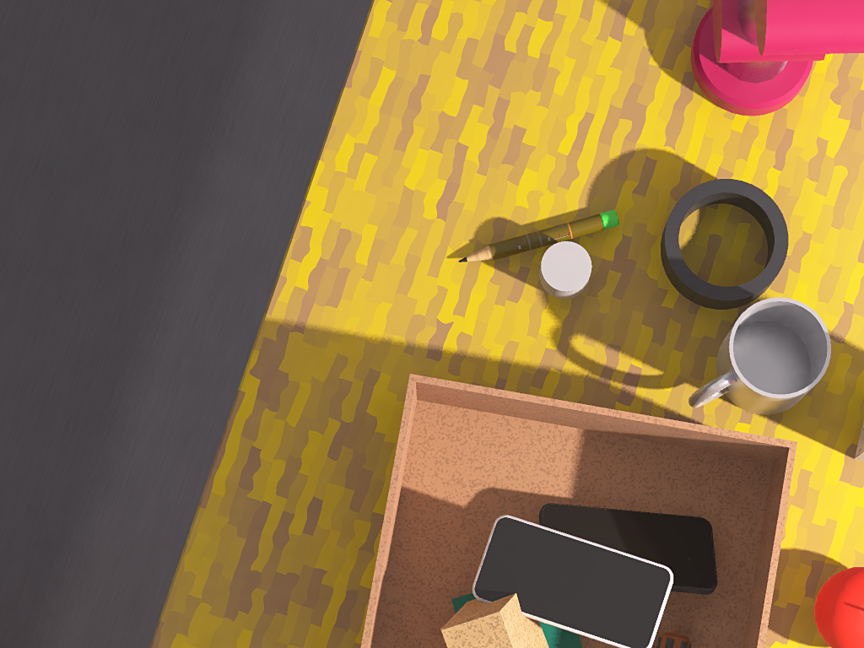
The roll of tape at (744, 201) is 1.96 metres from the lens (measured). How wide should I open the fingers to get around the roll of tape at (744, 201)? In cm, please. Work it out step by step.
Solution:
Distance from the camera ≈ 196.0 cm, as given
Opposite edges: (669, 217), (779, 271)
Span in pixels = √((779 - 669)² + (271 - 217)²) = 123 px
Focal length ≈ 3030 px
Physical span = distance from the camera × span in pixels / focal length = 196.0 × 123 / 3030 = 8.0 cm
